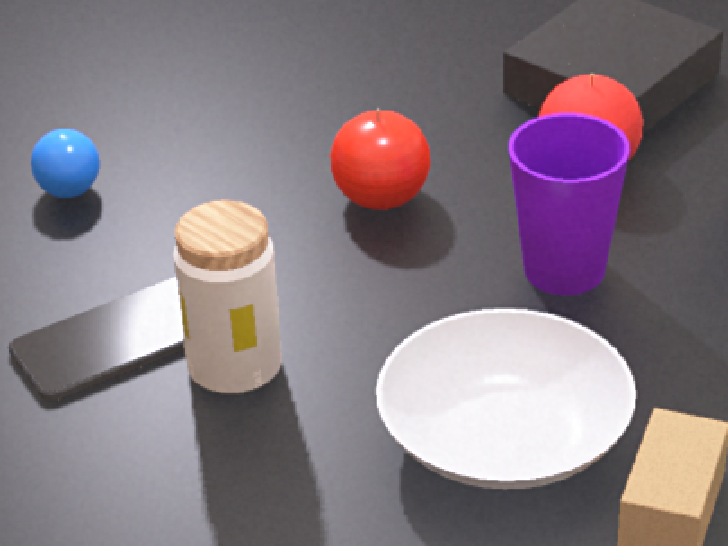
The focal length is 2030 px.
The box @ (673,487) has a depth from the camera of 47 inches.
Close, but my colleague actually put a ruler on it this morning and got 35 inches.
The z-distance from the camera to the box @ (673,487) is 35 inches.
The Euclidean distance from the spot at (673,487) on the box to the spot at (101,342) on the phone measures 12 inches.
